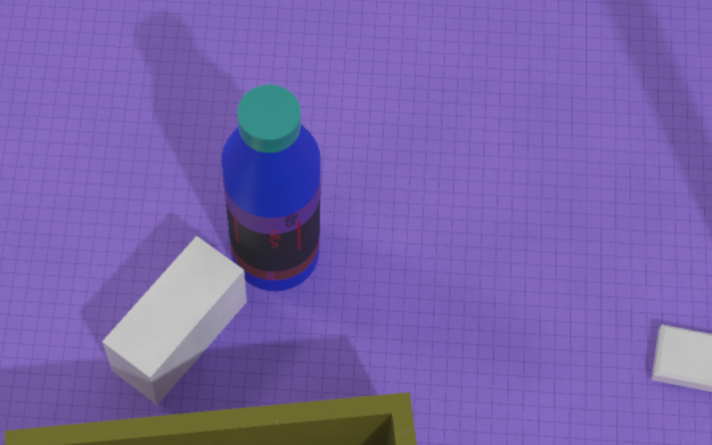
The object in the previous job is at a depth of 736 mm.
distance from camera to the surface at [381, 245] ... 893 mm
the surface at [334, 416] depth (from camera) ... 769 mm
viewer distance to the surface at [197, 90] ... 934 mm
